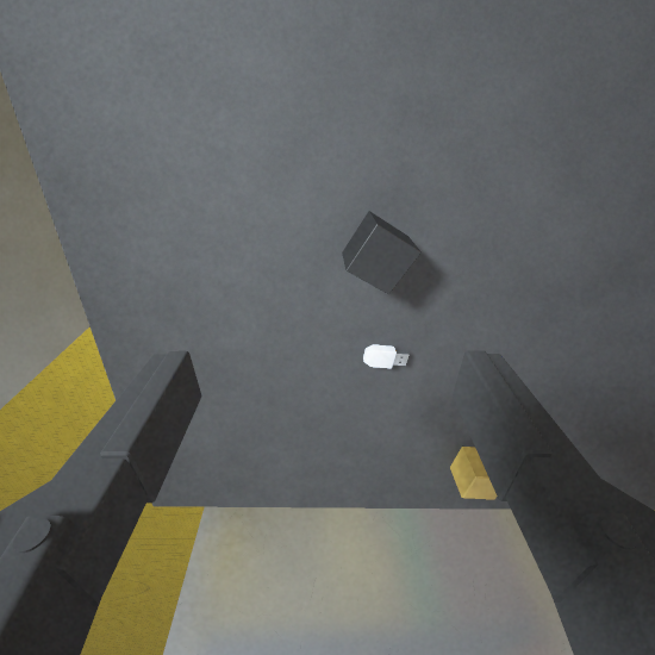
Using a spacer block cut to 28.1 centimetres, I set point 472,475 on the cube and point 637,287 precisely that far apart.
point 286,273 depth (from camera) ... 30.4 centimetres
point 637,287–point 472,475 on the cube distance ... 28.1 centimetres
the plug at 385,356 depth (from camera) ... 34.7 centimetres
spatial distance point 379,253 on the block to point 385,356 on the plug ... 13.2 centimetres
